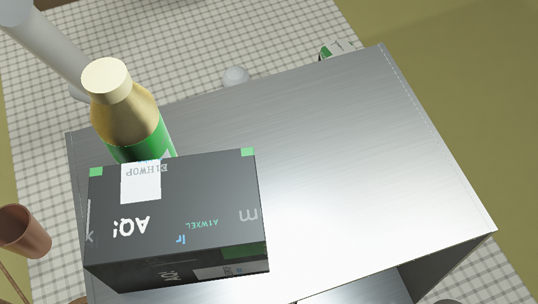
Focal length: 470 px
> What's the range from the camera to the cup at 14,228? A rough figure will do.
roughly 0.81 meters
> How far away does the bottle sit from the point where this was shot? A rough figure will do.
roughly 0.32 meters
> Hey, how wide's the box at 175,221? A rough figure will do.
roughly 0.12 meters
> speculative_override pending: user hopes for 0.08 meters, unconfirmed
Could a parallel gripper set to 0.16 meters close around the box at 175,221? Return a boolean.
true
